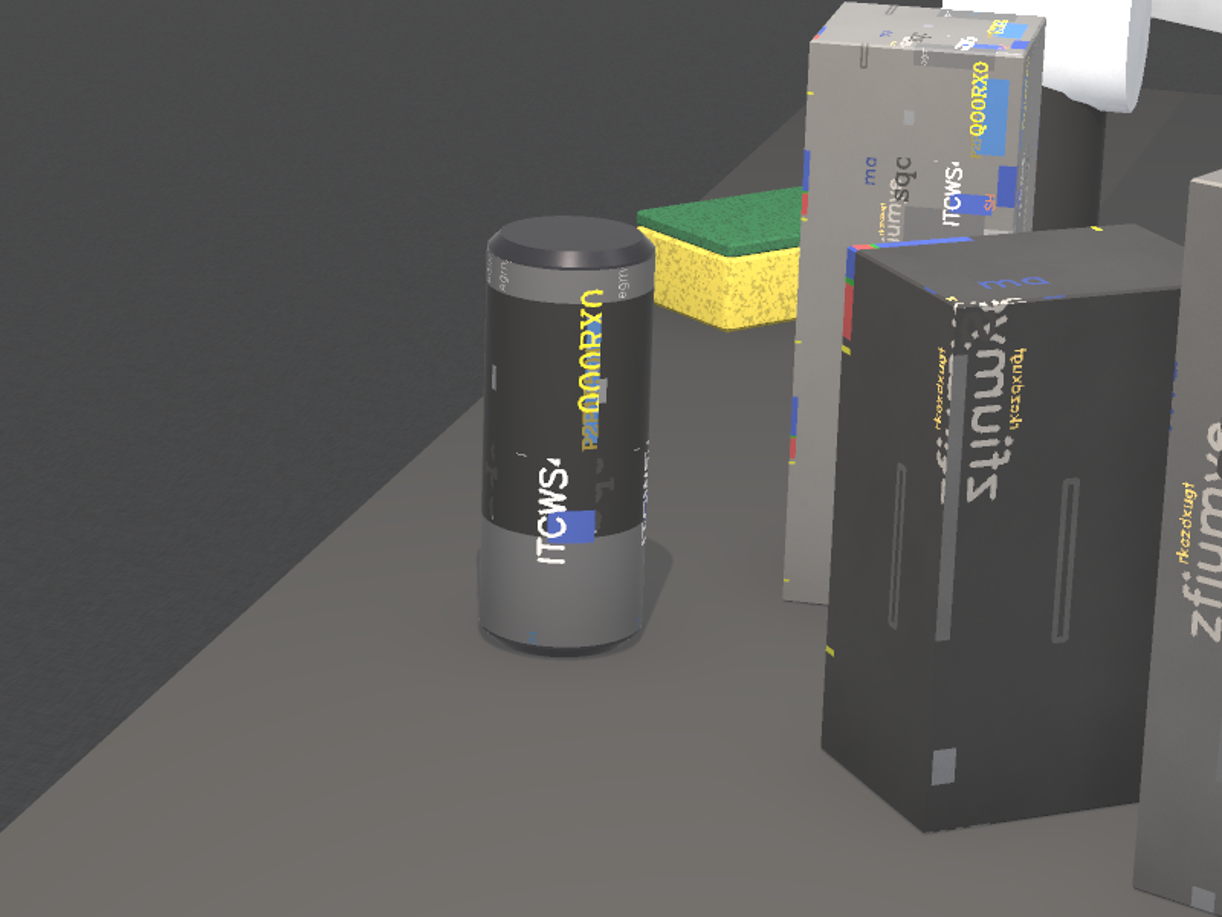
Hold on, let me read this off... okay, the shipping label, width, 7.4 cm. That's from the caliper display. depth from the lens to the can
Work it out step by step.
Actual span: about 5.2 cm
Edge pixels: (482, 434), (647, 438)
Span in the image = sqrt((647 - 482)^2 + (438 - 434)^2) = 165 px
Focal length: about 3710 px
Depth = focal length * actual span / span in the image = 3710 * 5.2 / 165 = 116.9 cm
